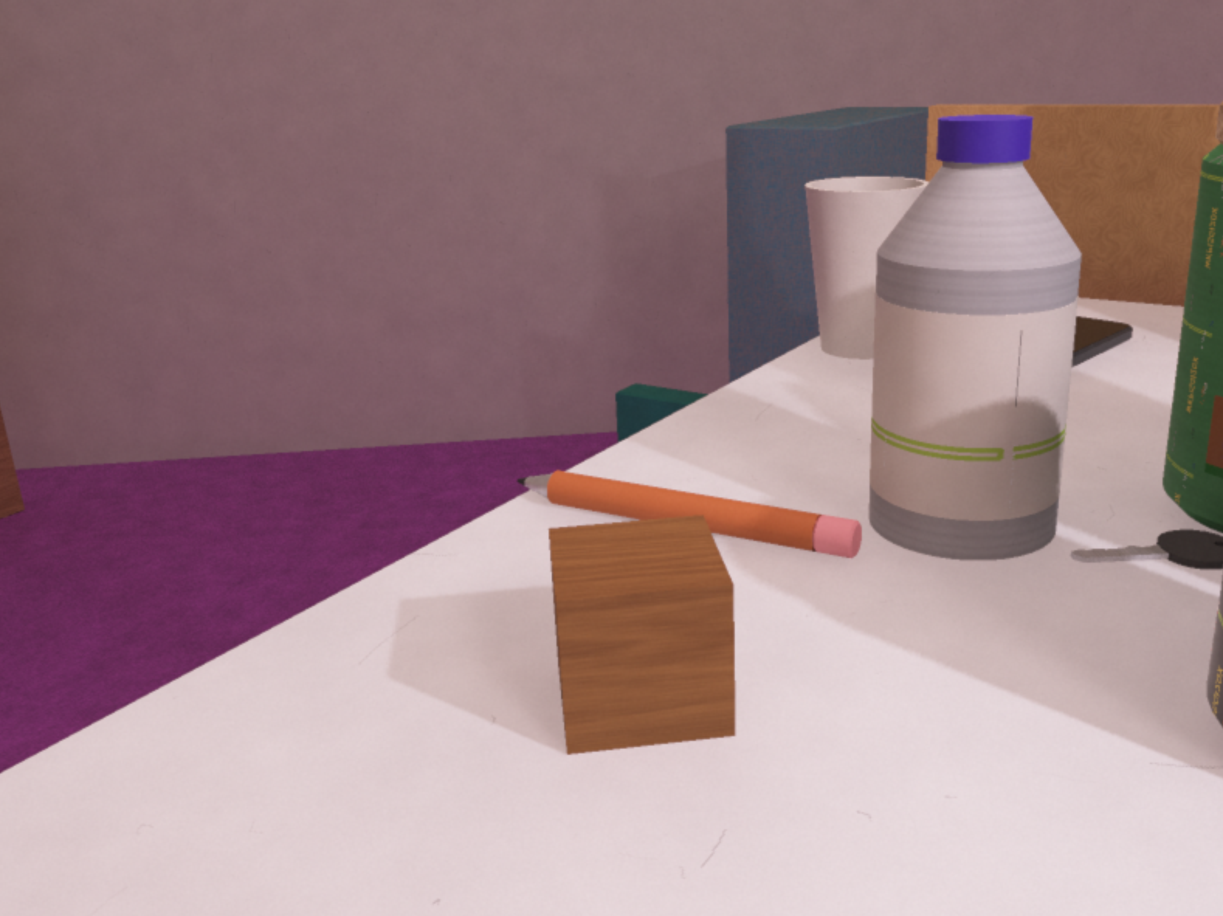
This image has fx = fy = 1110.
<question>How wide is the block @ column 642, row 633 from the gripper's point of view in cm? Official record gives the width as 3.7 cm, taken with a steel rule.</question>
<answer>3.7 cm wide.</answer>
